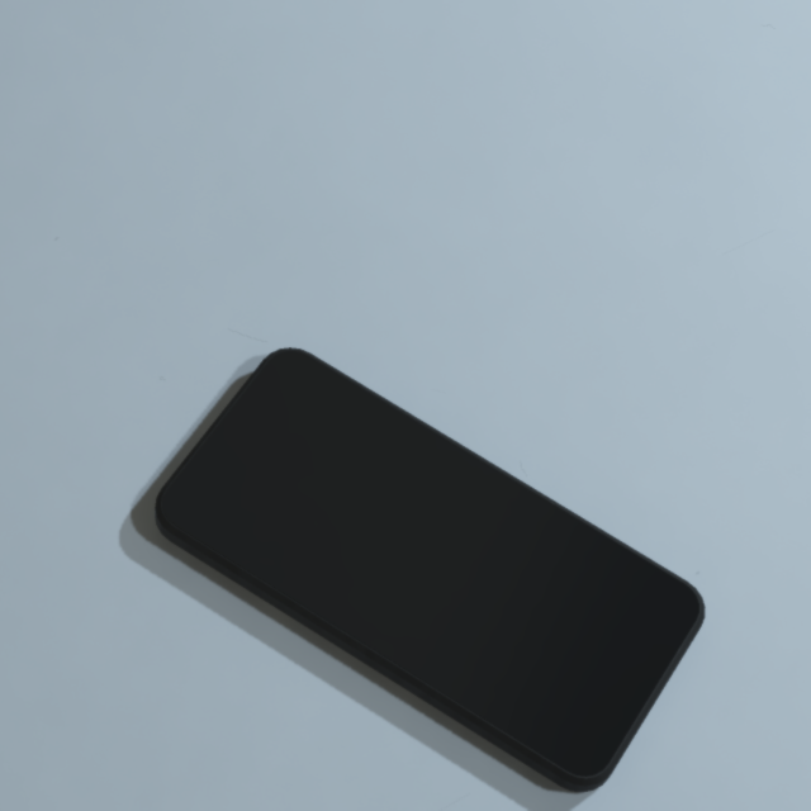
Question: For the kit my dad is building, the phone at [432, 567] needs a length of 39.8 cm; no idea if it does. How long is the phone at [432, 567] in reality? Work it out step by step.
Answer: Distance ≈ 60.5 cm
Edges: (211, 425), (654, 703)
Size in pixels = √((654 - 211)² + (703 - 425)²) = 523 px
Focal length ≈ 2270 px
Physical size = distance × size in pixels / focal length = 60.5 × 523 / 2270 = 13.9 cm
